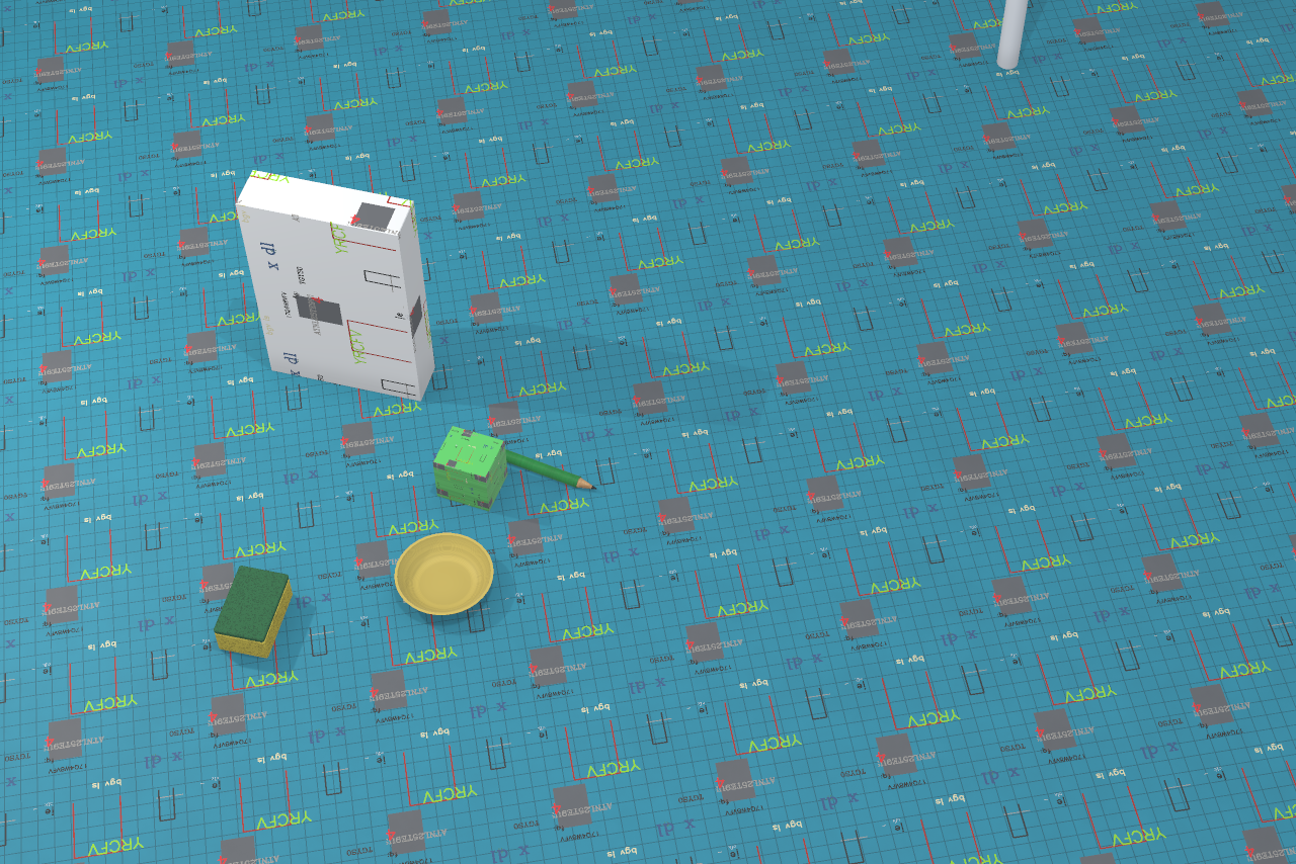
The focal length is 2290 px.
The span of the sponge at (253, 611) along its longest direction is 0.1 m.
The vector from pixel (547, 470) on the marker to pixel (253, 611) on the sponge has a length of 0.38 m.
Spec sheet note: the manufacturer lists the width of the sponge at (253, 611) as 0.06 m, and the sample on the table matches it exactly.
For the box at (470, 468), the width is 0.08 m.
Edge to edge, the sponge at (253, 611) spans 0.06 m.
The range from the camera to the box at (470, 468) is 2.39 m.
